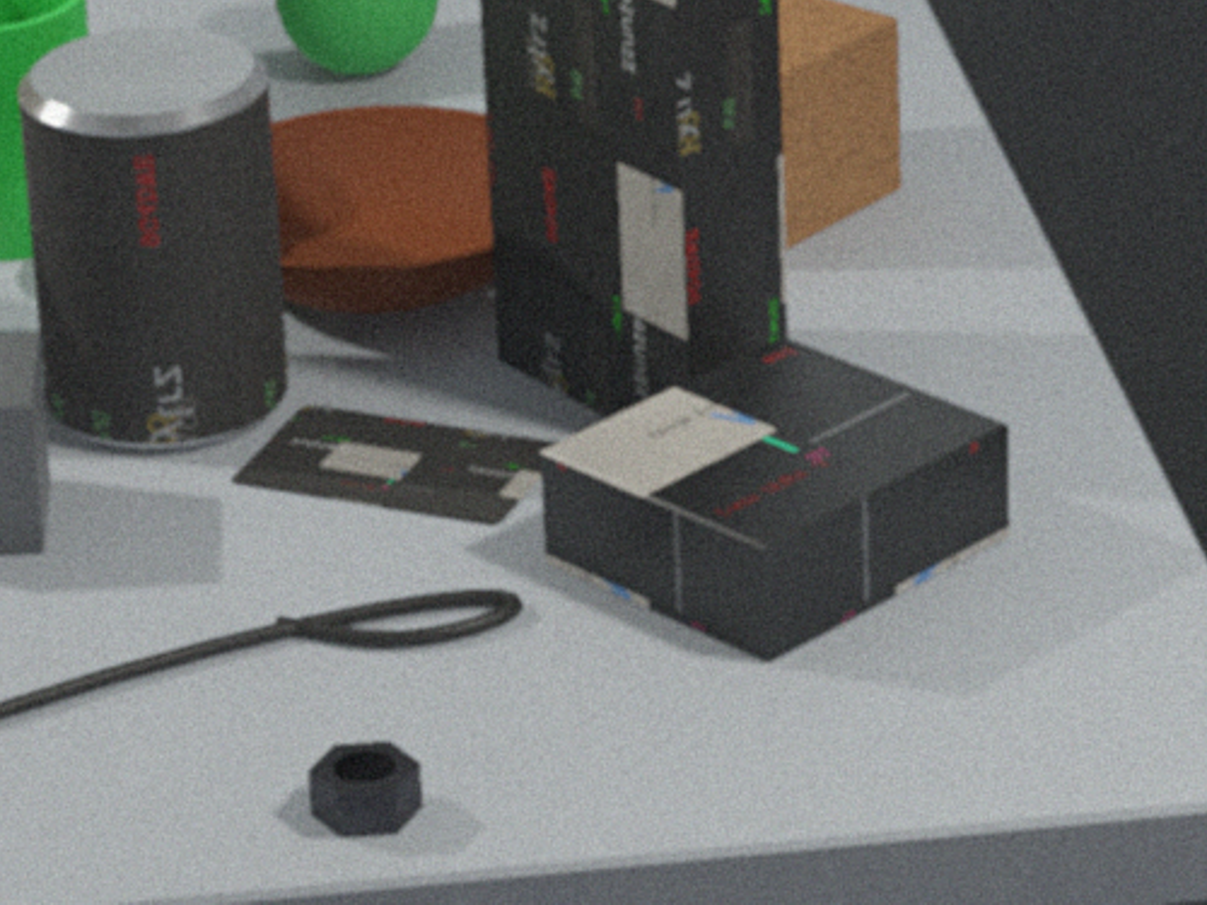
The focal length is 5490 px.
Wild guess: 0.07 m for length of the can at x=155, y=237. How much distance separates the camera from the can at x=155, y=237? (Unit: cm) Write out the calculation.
Real size ≈ 12.6 cm
Edges: (139, 30), (169, 451)
Size in pixels = sqrt((169 - 139)^2 + (451 - 30)^2) = 422 px
Depth = focal length * real size / size in pixels = 5490 * 12.6 / 422 = 163.9 cm
